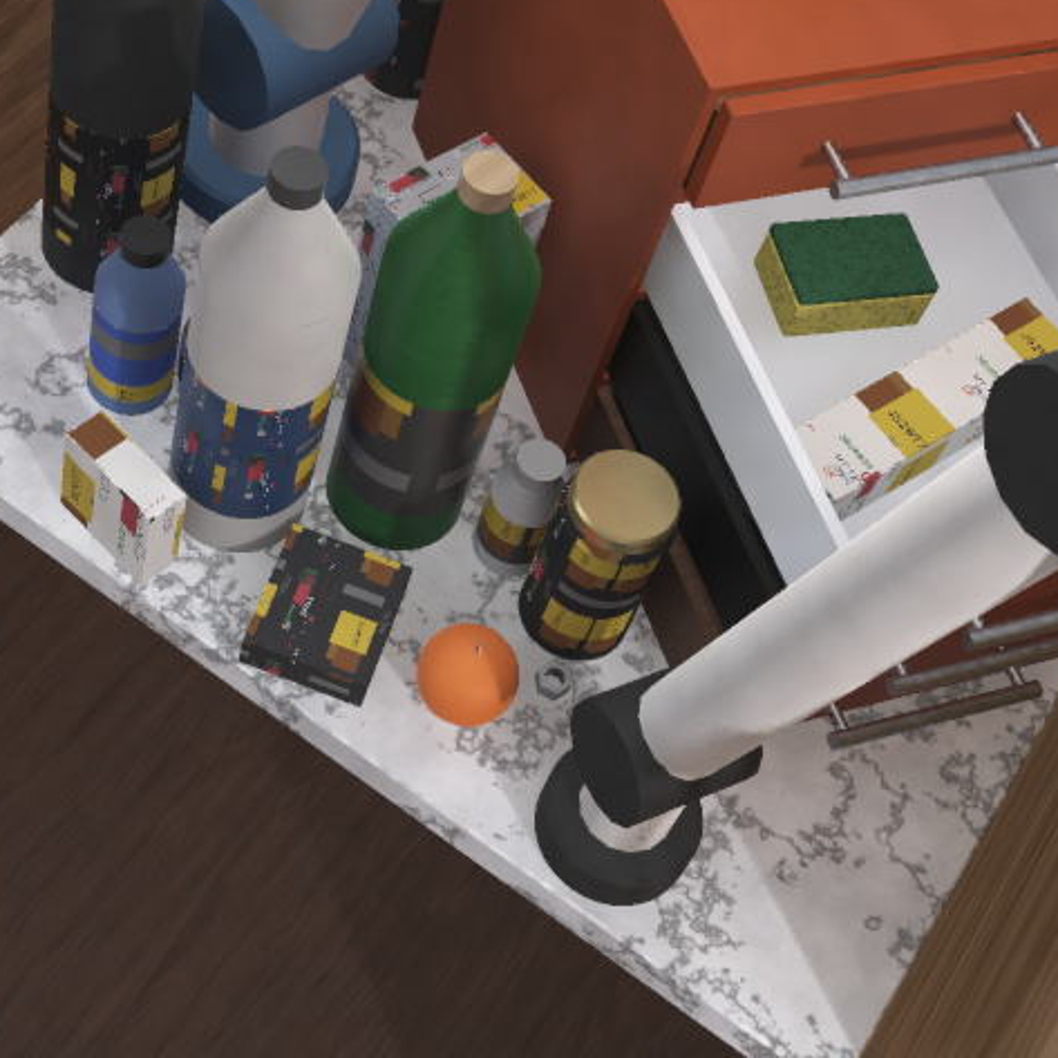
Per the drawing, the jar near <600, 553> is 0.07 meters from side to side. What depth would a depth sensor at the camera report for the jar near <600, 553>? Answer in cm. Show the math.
Actual size ≈ 7.0 cm (from the question)
Edge pixels: (546, 528), (650, 580)
Size in the image = √((650 - 546)² + (580 - 528)²) = 116 px
Focal length ≈ 2160 px
Distance = focal length × actual size / size in the image = 2160 × 7.0 / 116 = 130.3 cm
